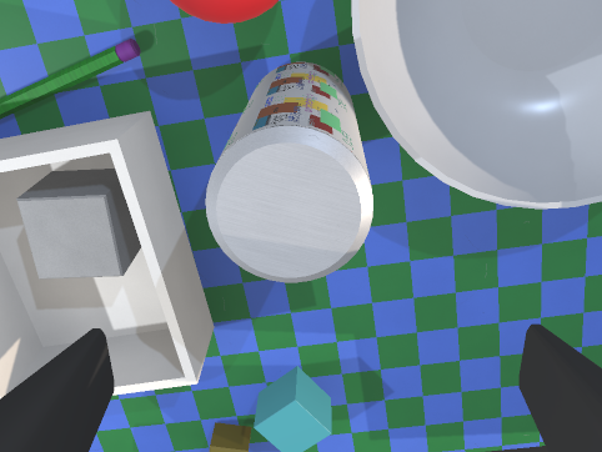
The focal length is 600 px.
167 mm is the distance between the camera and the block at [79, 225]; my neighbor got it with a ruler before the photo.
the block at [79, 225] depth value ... 167 mm
